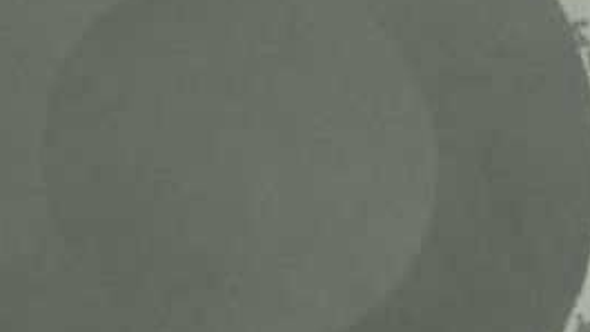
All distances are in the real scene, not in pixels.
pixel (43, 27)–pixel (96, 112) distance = 0.03 metres
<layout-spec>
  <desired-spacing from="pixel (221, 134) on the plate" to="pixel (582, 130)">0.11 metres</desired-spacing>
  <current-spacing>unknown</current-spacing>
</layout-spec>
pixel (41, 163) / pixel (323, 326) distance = 0.11 metres
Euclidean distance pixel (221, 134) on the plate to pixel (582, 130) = 0.12 metres
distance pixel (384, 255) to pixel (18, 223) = 0.12 metres
